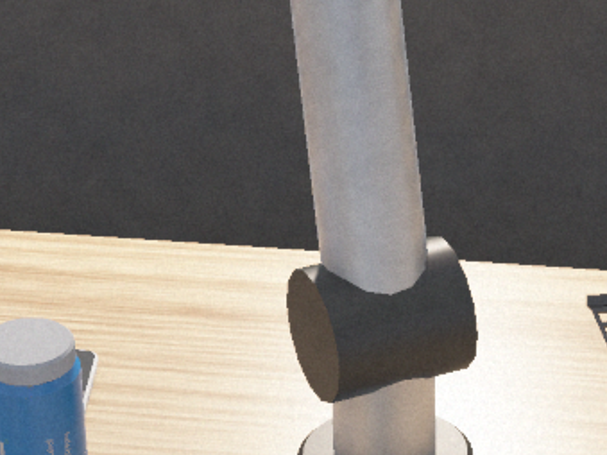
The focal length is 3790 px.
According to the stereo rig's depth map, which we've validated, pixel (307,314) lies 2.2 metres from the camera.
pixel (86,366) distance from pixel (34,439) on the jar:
0.2 metres.
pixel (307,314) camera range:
2.2 metres.
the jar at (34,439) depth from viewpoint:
2.2 metres.
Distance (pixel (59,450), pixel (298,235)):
0.6 metres.
